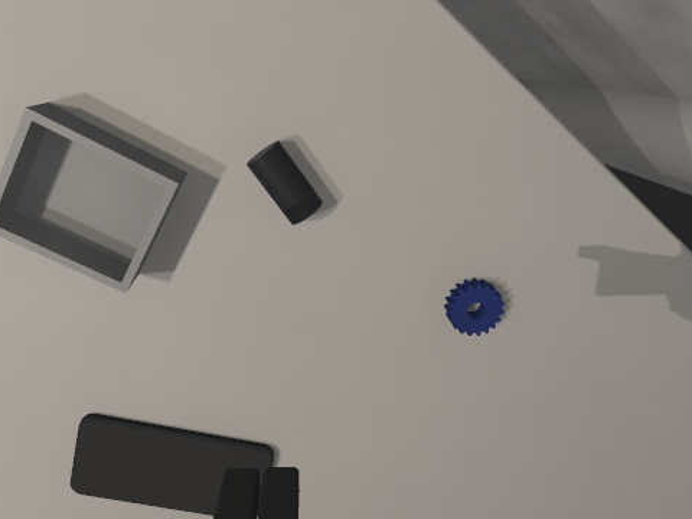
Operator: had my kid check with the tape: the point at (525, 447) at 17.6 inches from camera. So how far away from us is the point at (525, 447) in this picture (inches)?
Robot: 17.6 inches
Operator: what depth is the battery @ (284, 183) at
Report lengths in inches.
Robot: 13.5 inches
